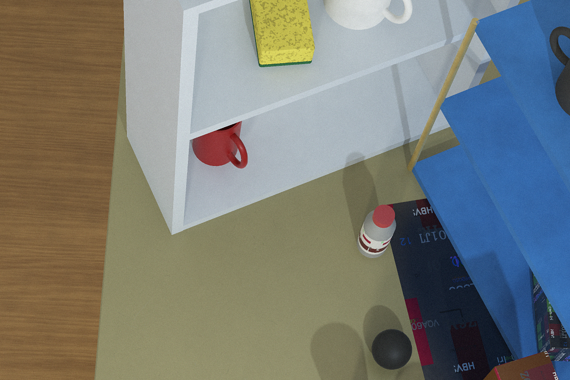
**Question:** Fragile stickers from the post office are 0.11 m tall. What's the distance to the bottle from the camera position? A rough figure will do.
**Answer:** around 1.9 m

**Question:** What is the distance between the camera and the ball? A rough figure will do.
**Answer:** around 1.9 m

